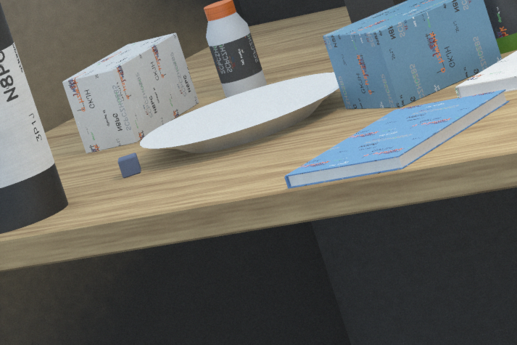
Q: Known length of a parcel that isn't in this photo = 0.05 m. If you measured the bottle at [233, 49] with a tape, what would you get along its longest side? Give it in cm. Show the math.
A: Distance from the camera ≈ 324.4 cm
Opposite edges: (217, 2), (246, 91)
Size in the image = √((246 − 217)² + (91 − 2)²) = 94 px
Focal length ≈ 3260 px
Actual size = distance from the camera × size in the image / focal length = 324.4 × 94 / 3260 = 9.4 cm
